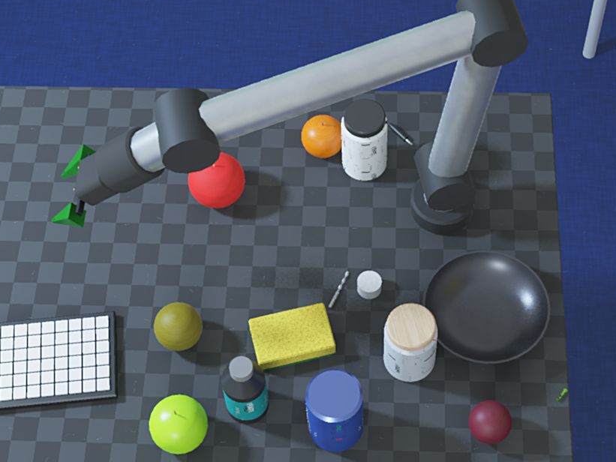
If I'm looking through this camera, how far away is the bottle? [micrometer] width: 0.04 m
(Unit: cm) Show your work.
Real size = 4.0 cm, as given
Edge pixels: (224, 394), (265, 386)
Apparent size = √((265 − 224)² + (394 − 386)²) = 42 px
Focal length ≈ 1380 px
Depth = focal length × real size ÷ apparent size = 1380 × 4.0 ÷ 42 = 131.4 cm
